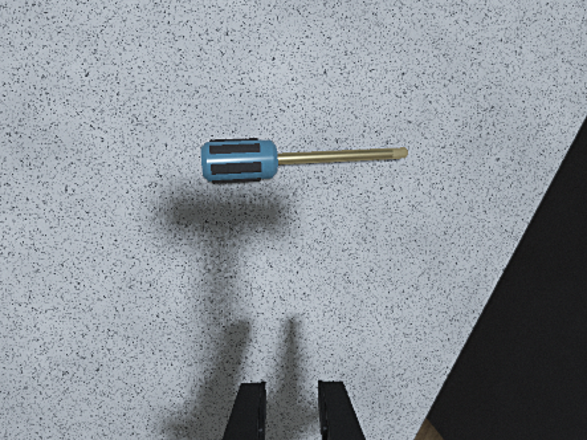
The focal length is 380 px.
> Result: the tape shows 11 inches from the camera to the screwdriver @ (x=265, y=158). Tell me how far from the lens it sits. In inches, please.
11 inches
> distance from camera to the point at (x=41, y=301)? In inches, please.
11.6 inches
